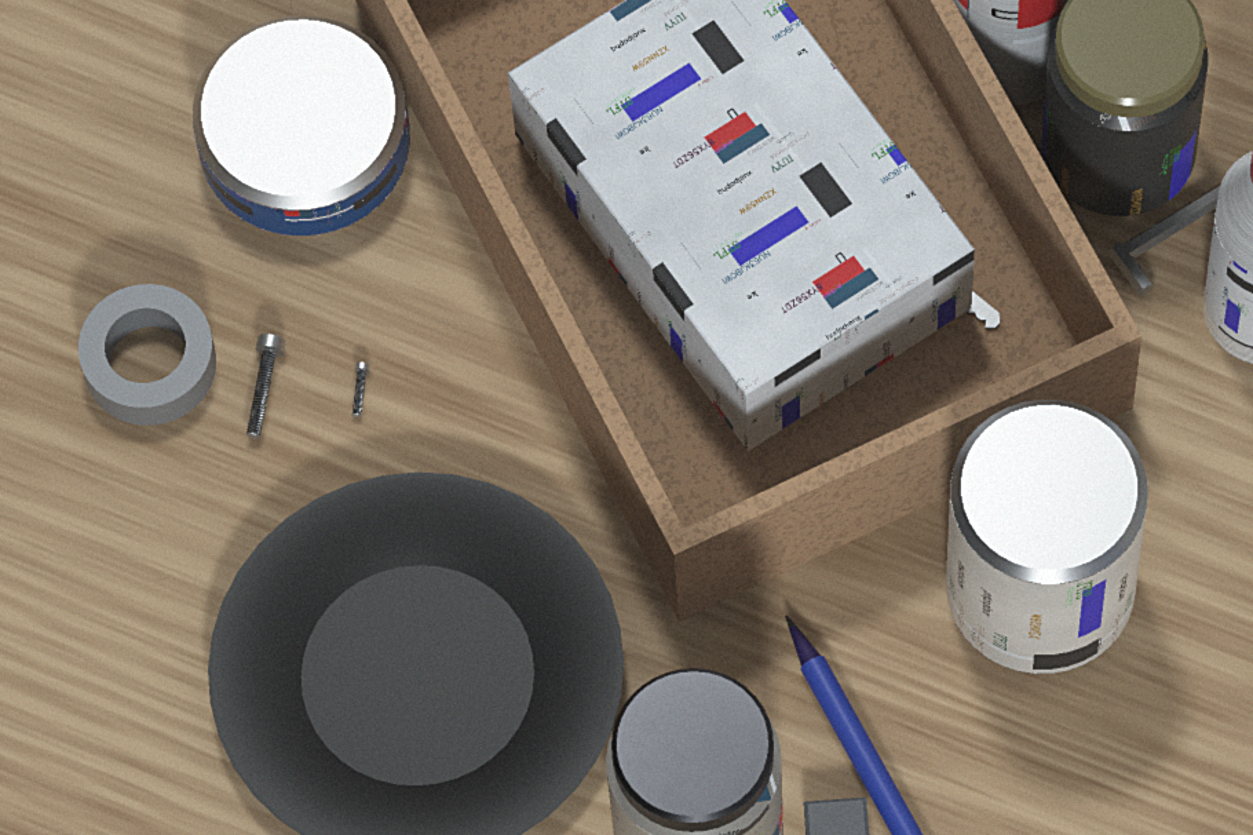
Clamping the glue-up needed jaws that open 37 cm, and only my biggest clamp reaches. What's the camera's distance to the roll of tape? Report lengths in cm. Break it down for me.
Actual size ≈ 5.2 cm
Opposite edges: (83, 370), (211, 338)
Size in pixels = √((211 - 83)² + (370 - 338)²) = 132 px
Focal length ≈ 6020 px
Depth = focal length × actual size / size in pixels = 6020 × 5.2 / 132 = 237.2 cm
